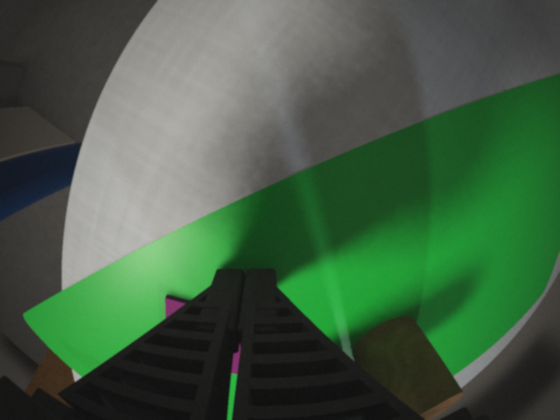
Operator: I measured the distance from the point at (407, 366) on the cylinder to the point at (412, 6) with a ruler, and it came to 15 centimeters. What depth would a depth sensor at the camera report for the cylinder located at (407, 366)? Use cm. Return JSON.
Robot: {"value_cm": 7.6}
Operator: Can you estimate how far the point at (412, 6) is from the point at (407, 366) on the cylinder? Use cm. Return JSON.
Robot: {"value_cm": 15}
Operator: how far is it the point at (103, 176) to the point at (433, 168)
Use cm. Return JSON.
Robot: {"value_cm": 12.5}
